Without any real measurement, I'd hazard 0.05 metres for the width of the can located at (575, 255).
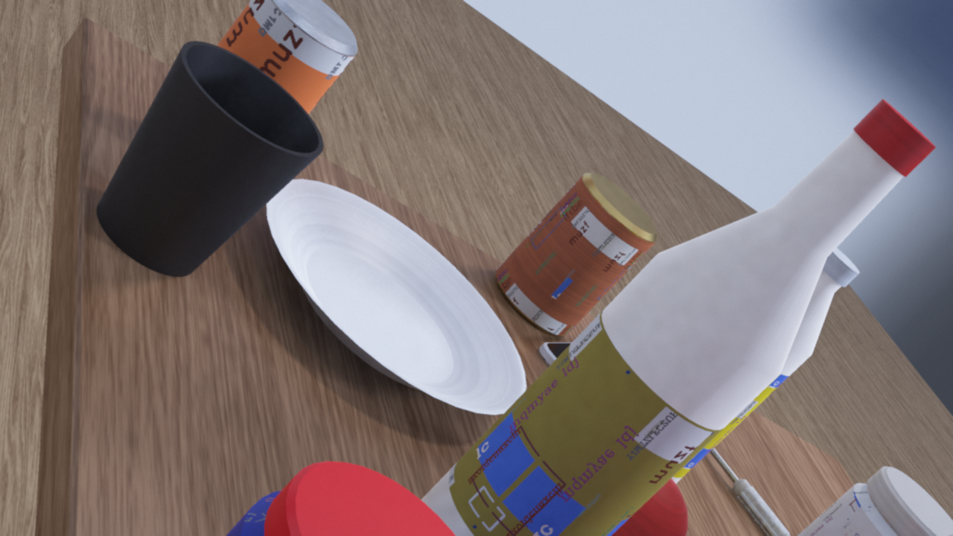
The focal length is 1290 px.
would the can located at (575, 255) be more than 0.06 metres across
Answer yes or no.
Yes

